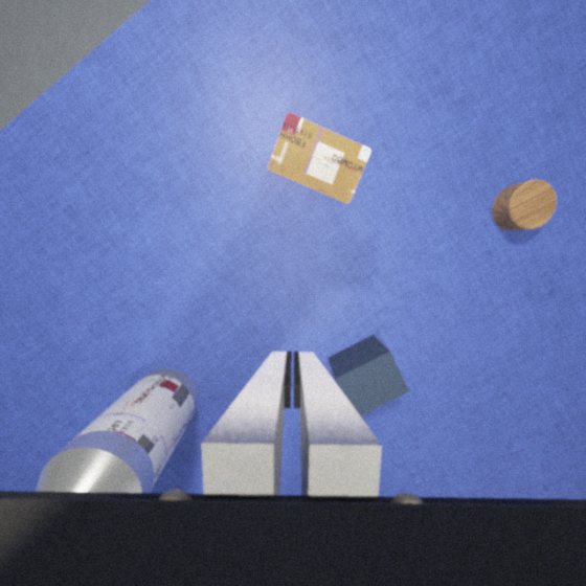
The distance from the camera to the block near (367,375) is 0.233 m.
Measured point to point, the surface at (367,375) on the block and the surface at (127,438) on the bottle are 0.195 m apart.
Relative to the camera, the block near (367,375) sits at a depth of 0.233 m.
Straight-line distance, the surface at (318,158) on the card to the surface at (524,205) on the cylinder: 0.192 m.
